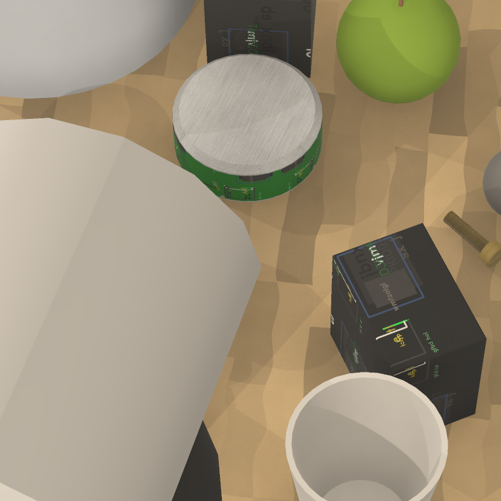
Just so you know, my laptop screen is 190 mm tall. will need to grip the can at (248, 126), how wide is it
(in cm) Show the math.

Distance ≈ 118.8 cm
Endpoints: (173, 128), (322, 128)
Size in pixels = 322 − 173 = 149 px
Focal length ≈ 2110 px
Physical size = distance × size in pixels ÷ focal length = 118.8 × 149 ÷ 2110 = 8.4 cm
